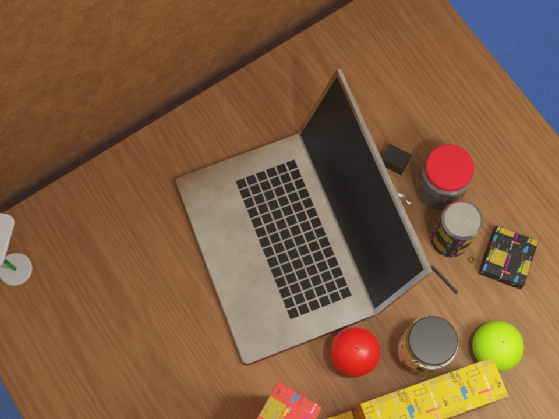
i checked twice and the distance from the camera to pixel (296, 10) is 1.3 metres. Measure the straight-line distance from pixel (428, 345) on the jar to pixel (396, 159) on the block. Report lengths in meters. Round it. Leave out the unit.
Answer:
0.3
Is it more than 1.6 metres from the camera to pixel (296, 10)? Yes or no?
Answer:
no
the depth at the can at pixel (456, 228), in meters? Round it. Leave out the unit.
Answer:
1.1
